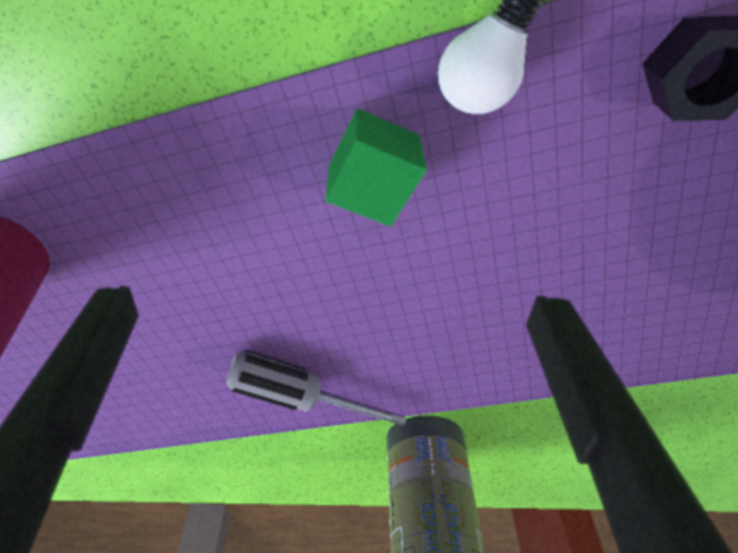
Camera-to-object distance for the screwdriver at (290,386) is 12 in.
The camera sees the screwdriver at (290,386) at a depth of 12 in.
